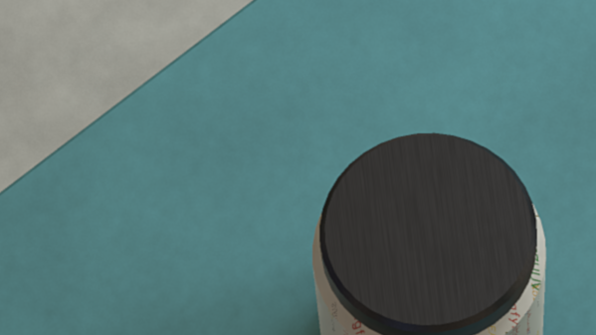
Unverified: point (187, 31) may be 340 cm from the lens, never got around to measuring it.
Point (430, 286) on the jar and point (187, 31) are 103 cm apart.
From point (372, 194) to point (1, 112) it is 101 cm.
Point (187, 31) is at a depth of 216 cm.
